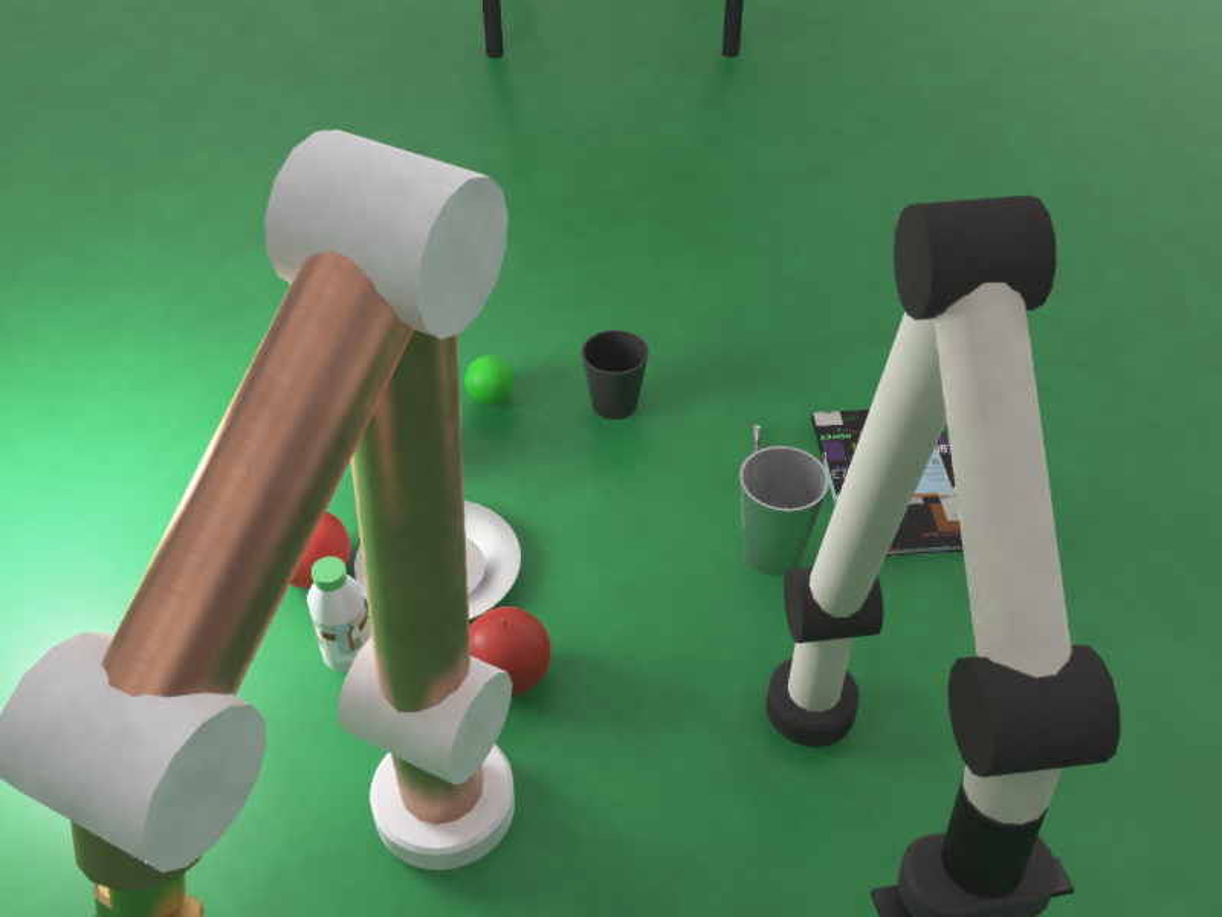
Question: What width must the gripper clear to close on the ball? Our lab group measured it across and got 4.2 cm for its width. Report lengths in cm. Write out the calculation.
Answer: Actual size ≈ 4.2 cm, as given
No estimate is needed, so the answer is 4.2 cm.
